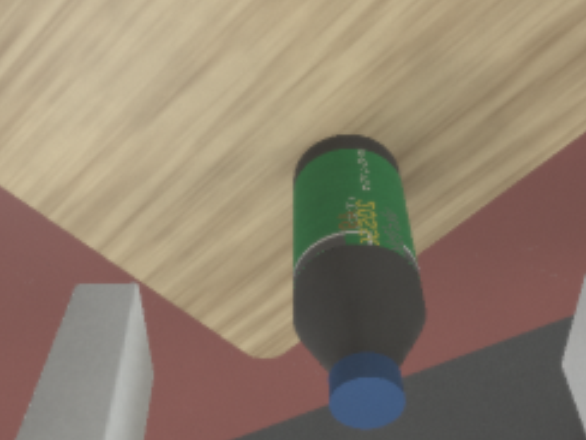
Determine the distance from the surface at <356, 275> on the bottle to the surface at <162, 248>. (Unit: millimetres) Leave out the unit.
172
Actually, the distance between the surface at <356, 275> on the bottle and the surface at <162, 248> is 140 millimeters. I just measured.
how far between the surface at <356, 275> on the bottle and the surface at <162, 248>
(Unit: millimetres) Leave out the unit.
140
